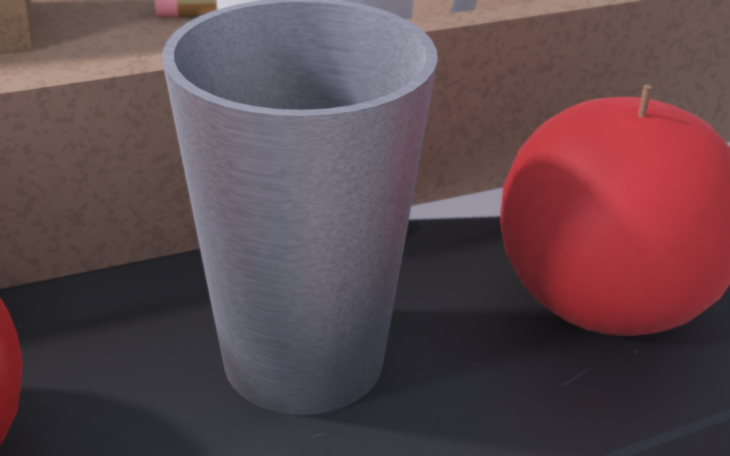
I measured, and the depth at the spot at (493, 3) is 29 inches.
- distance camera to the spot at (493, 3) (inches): 29
